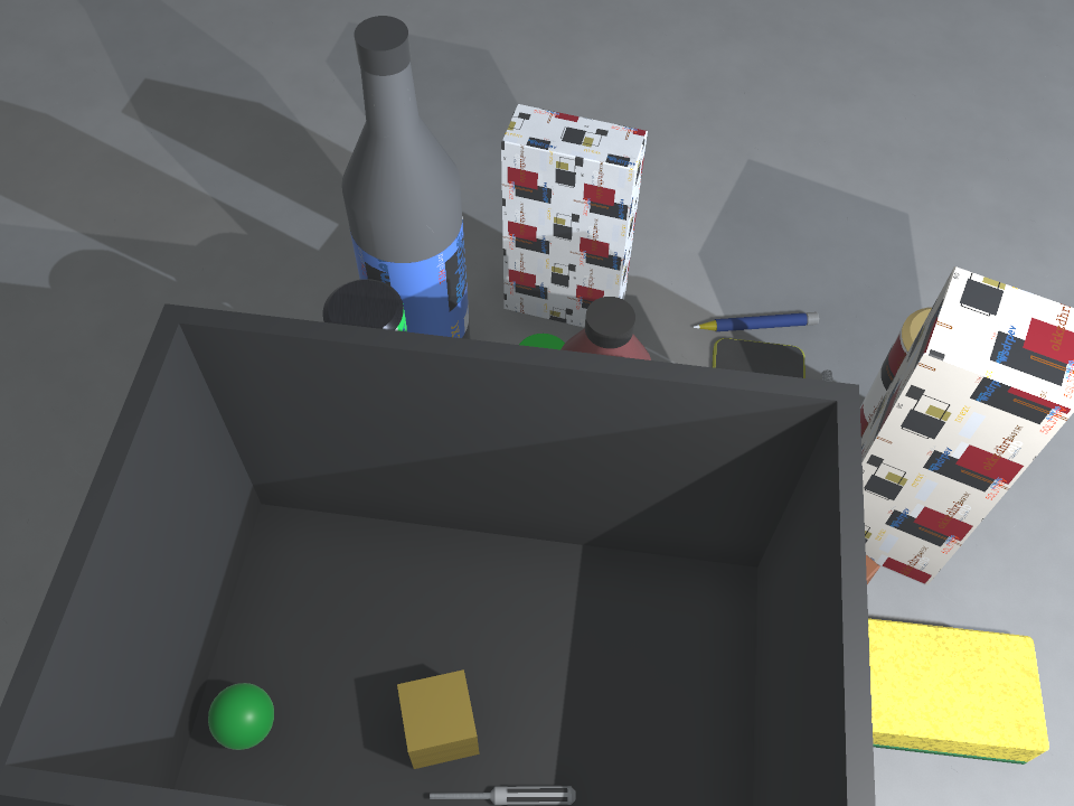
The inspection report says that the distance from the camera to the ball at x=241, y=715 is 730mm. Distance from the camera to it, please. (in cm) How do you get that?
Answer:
Distance from the camera ≈ 73.0 cm, as given
So the depth is 73.0 cm.
